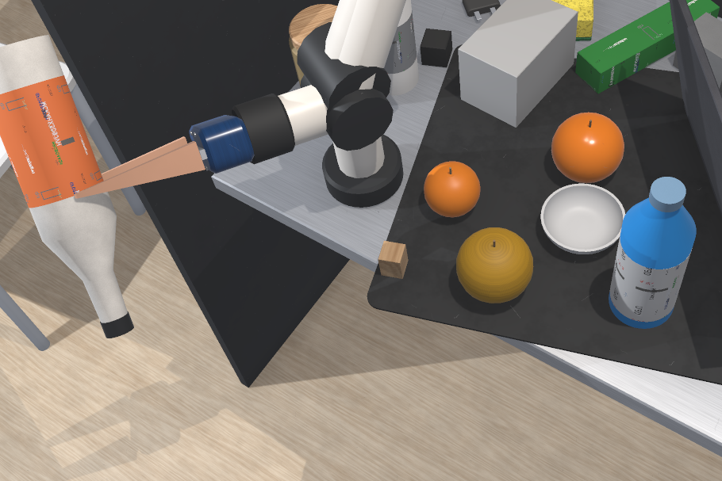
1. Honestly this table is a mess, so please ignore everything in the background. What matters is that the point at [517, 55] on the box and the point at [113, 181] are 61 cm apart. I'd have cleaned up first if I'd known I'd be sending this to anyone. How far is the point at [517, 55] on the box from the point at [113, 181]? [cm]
61 cm
